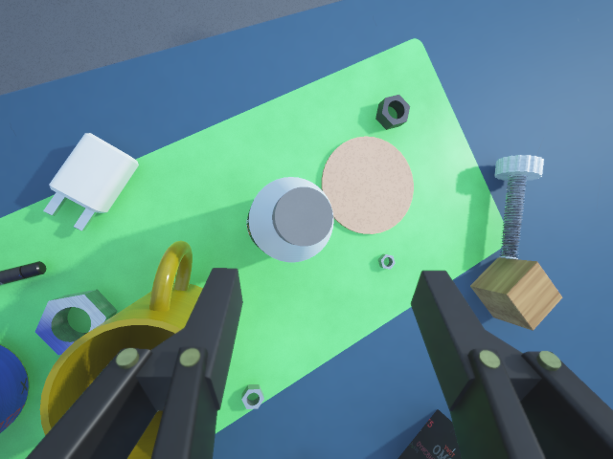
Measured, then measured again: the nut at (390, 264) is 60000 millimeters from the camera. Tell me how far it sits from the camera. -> It looks closer to 283 millimeters, so I'd double-check that 60000 millimeters.
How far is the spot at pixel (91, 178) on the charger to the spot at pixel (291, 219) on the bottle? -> 162 millimeters
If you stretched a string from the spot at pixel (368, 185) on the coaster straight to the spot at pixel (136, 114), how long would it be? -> 203 millimeters
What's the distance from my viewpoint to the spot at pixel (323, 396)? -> 273 millimeters
